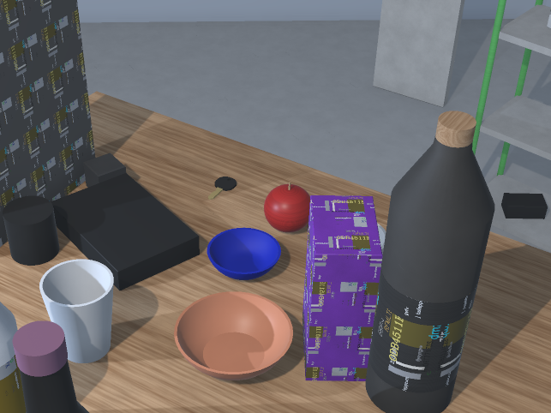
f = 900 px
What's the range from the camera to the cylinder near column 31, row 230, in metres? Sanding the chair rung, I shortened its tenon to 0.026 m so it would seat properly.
1.016
